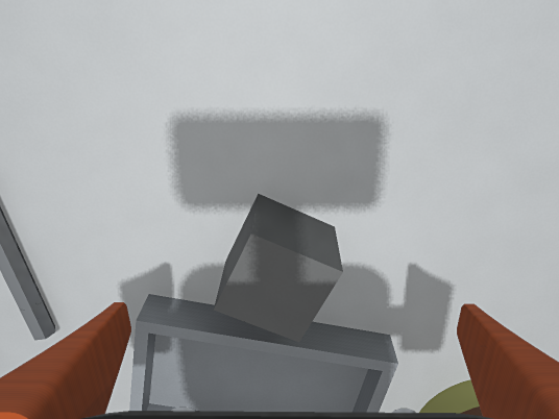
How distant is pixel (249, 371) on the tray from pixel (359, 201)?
94 mm
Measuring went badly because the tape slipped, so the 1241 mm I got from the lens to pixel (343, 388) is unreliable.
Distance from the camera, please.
208 mm
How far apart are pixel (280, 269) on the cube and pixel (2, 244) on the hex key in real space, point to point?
108 mm
